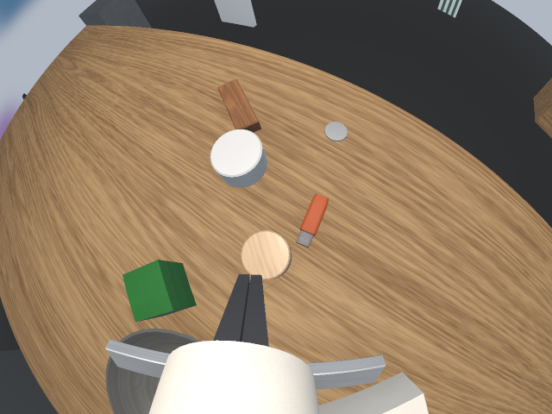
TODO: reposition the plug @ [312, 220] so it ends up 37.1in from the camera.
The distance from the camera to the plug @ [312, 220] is 8.4in.
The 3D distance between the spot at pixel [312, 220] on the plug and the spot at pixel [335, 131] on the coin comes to 4in.
